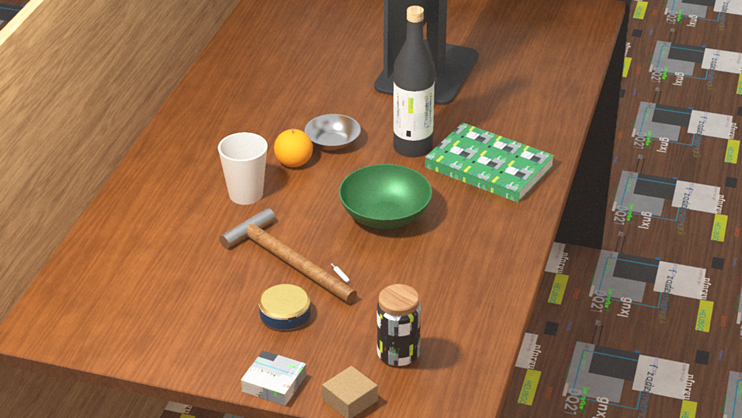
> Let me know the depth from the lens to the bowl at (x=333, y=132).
2.85 m
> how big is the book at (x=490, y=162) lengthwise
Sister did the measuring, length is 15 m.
That 15 m doesn't fit this picture. I'd estimate 0.21 m.
